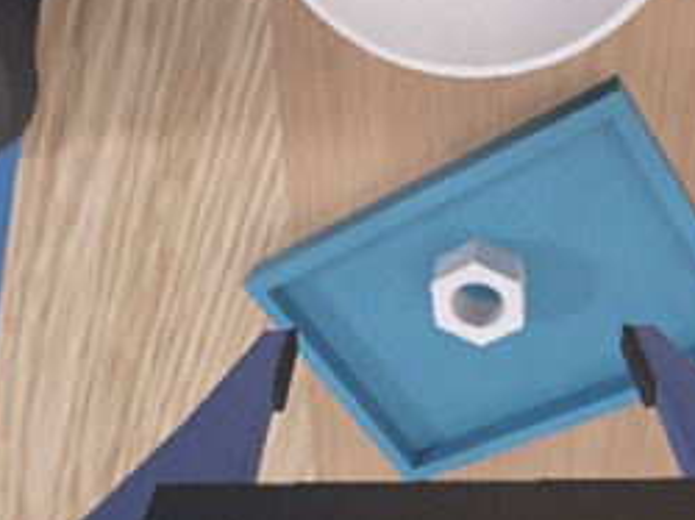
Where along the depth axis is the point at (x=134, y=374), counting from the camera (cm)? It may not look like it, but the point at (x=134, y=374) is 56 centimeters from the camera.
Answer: 56
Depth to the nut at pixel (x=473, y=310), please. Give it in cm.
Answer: 45.3
